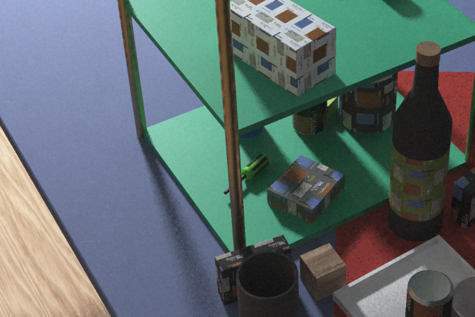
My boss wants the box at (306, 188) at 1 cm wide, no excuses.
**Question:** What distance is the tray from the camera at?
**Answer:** 134 cm

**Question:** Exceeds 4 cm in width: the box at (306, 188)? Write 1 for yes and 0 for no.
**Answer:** 1

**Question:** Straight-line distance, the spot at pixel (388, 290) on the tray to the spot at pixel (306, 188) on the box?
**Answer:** 19 cm

